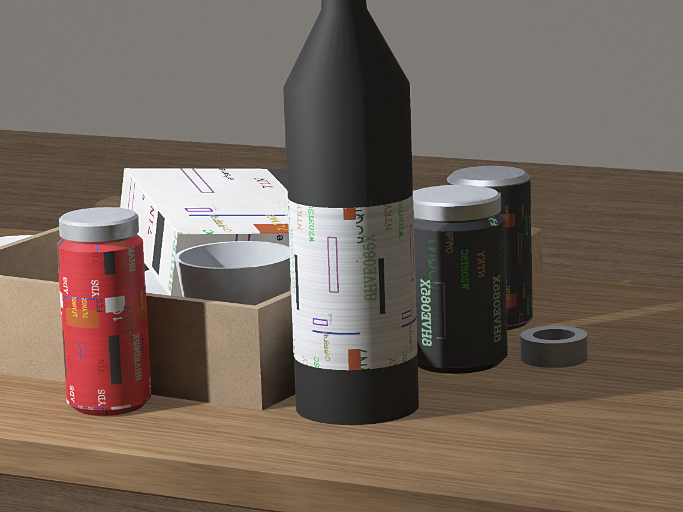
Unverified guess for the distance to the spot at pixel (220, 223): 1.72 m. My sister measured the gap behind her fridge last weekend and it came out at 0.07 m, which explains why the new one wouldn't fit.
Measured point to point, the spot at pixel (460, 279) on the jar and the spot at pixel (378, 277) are 0.13 m apart.
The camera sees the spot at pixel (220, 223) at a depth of 1.94 m.
